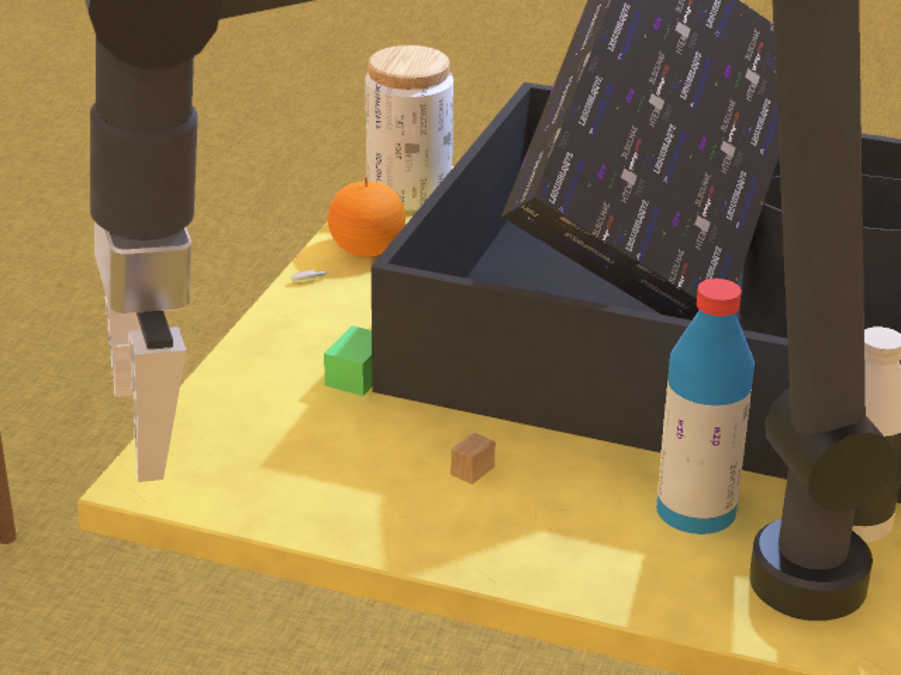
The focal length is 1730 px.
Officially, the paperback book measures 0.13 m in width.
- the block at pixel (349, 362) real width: 0.04 m
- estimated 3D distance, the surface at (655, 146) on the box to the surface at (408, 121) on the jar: 0.35 m
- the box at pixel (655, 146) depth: 1.38 m
